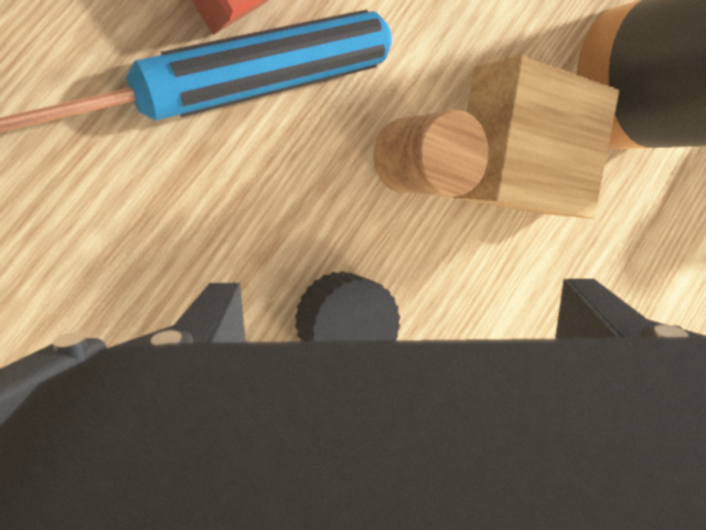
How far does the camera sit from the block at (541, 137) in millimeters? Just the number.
182
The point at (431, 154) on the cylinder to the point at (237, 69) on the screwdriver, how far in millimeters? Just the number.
59
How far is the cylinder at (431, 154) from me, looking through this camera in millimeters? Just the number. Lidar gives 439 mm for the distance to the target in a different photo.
158
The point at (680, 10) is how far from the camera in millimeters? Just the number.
184
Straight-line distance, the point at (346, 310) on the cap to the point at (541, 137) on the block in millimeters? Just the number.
87
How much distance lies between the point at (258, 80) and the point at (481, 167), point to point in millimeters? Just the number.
71
